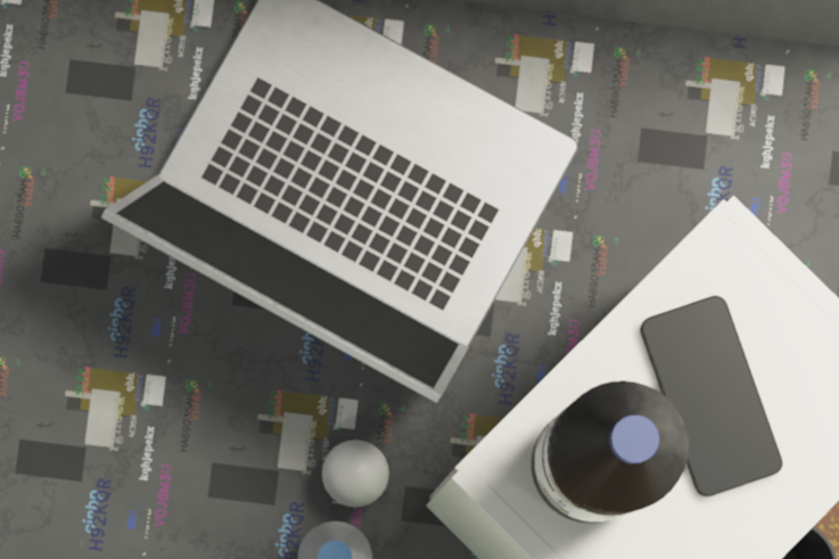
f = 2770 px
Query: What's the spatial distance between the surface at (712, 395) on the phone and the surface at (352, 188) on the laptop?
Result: ~0.65m.
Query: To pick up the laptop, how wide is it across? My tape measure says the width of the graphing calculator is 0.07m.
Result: ~0.34m.
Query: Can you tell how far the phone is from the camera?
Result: ~2.08m.
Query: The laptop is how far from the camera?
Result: ~2.64m.
